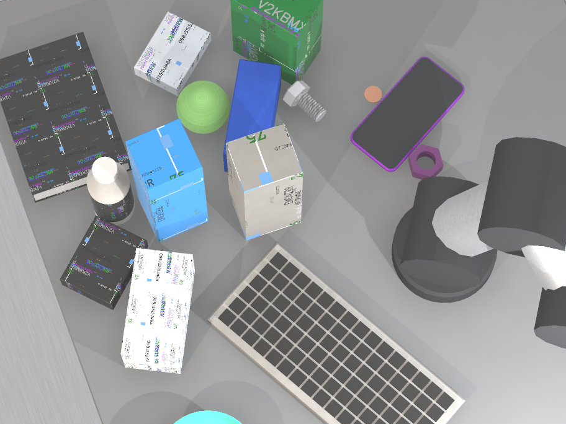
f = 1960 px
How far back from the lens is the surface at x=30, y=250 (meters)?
3.17 metres.
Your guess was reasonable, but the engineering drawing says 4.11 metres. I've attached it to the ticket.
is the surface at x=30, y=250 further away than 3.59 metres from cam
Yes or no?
Yes.
